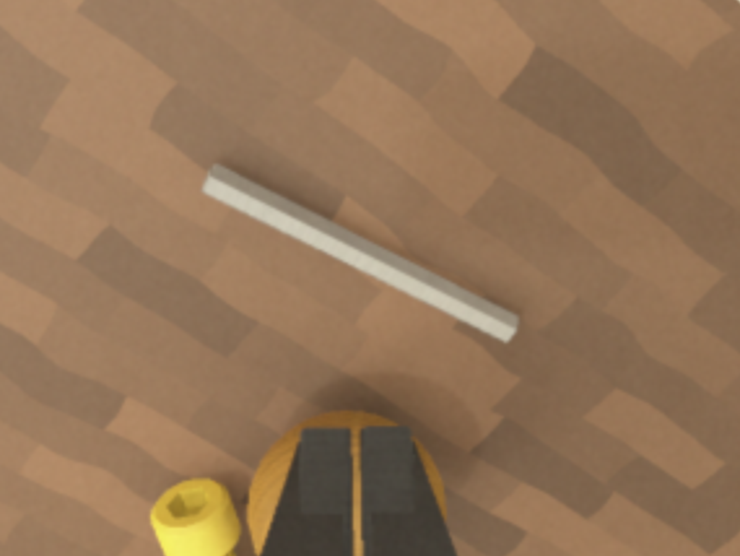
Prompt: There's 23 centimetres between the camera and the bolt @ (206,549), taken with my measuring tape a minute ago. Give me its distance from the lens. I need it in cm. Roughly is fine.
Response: 23 centimetres.

